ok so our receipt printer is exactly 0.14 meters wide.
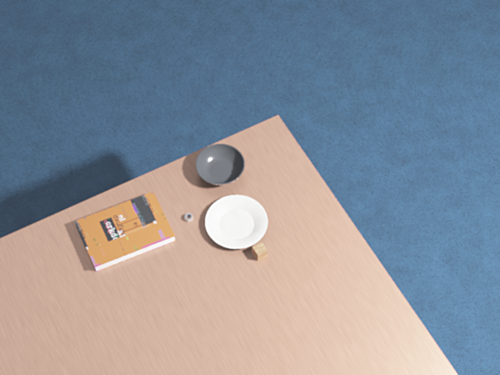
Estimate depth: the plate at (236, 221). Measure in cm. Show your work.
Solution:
Real size ≈ 15.5 cm
Edges: (205, 221), (267, 221)
Apparent size = 267 - 205 = 62 px
Focal length ≈ 1130 px
Depth = focal length × real size / apparent size = 1130 × 15.5 / 62 = 282.5 cm
